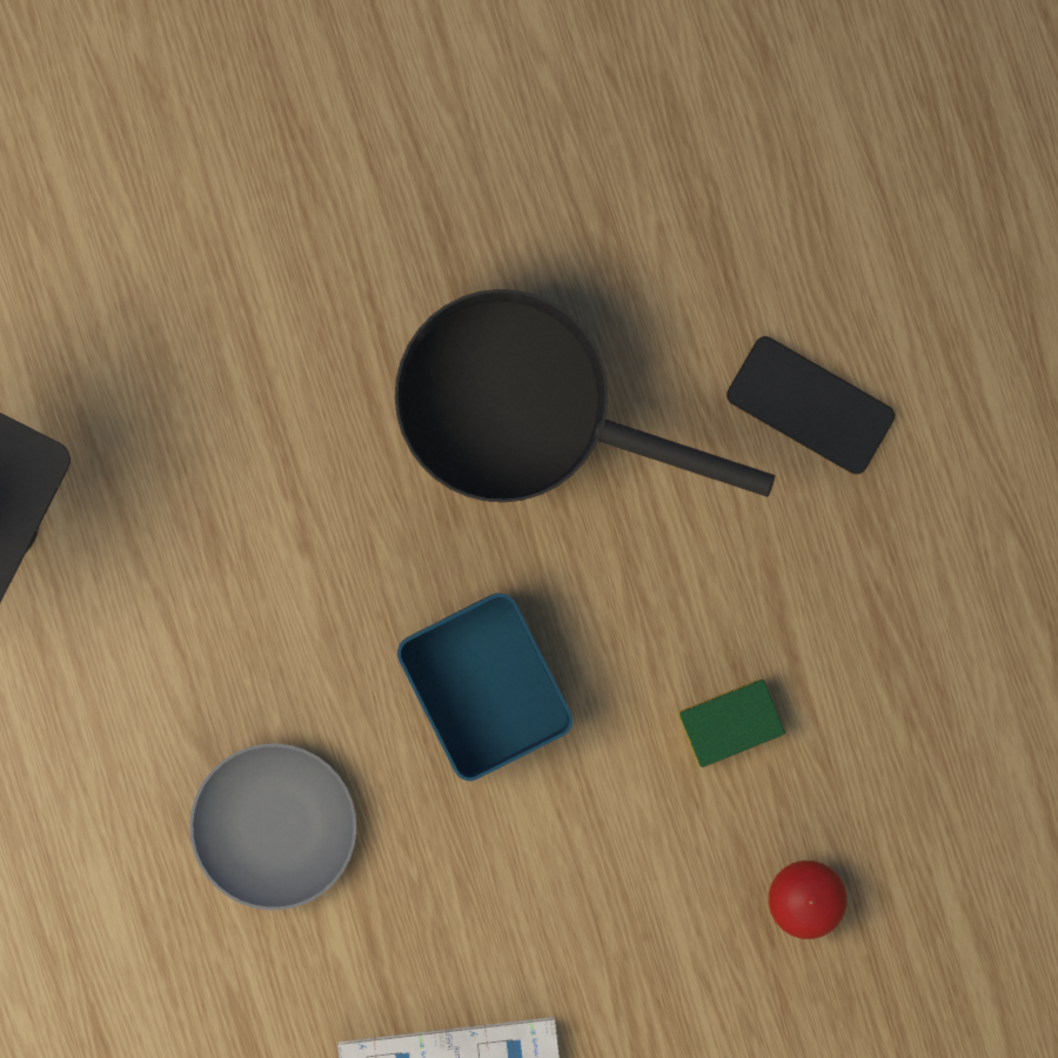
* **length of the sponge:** 0.09 metres
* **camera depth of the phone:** 4.82 metres
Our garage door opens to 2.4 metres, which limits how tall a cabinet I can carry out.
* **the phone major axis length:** 0.15 metres
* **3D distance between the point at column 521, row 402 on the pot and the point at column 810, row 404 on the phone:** 0.28 metres
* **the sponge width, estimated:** 0.06 metres
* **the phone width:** 0.07 metres
